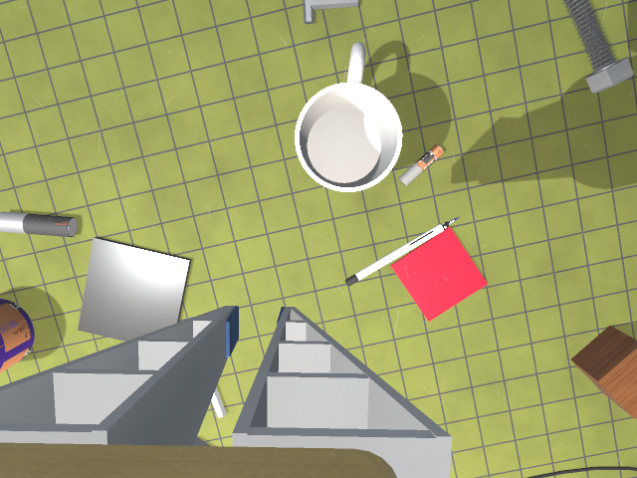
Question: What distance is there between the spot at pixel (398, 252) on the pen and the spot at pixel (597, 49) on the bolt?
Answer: That's roughly 23.3 centimeters.

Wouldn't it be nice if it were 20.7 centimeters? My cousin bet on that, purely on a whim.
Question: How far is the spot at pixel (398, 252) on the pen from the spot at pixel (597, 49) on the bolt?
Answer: About 23.3 centimeters.

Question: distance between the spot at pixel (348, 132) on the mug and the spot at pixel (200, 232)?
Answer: Straight line: 16.2 centimeters.

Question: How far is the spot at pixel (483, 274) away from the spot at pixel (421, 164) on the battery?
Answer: About 11.7 centimeters, straight-line.

